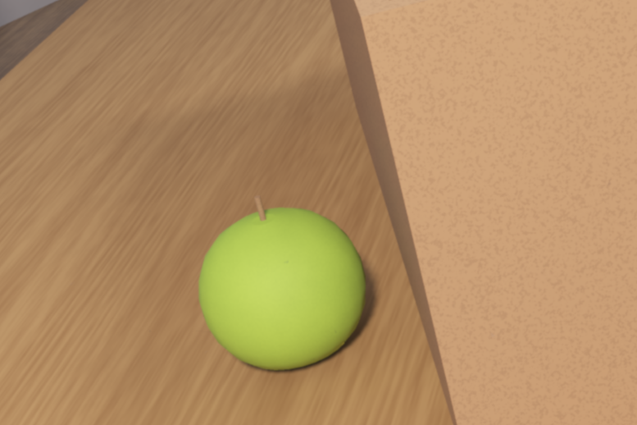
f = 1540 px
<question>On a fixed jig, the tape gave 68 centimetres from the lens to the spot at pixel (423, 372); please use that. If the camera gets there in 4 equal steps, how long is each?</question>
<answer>17 centimetres</answer>
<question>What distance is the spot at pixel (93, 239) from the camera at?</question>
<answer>About 91.4 centimetres</answer>
